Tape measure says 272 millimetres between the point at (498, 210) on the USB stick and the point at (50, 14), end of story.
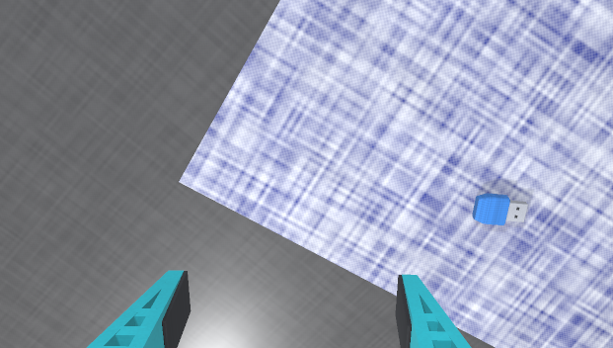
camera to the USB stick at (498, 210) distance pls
348 millimetres
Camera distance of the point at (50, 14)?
320 millimetres
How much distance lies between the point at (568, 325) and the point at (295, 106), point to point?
234 millimetres
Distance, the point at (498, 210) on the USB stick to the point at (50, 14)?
272 millimetres
